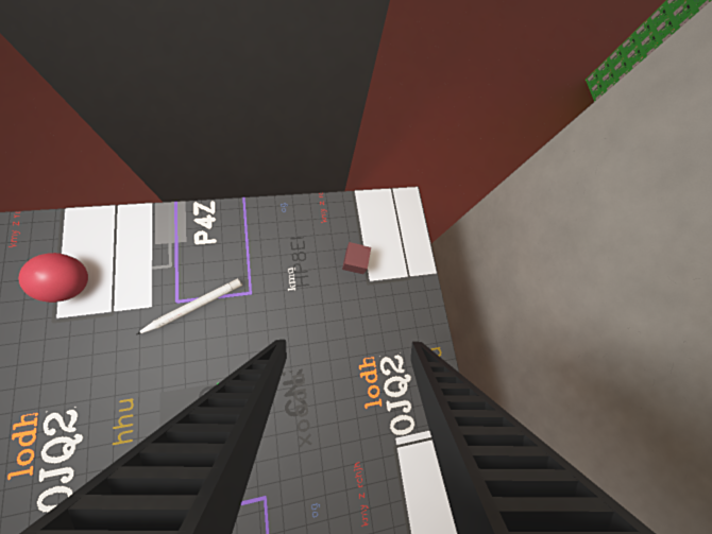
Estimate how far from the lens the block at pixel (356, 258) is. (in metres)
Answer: 0.414
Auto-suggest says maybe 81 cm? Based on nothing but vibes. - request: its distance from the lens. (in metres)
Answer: 0.414
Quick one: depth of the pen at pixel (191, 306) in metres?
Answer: 0.386
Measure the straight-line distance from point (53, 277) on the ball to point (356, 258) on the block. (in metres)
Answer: 0.337
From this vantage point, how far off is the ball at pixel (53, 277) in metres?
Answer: 0.334
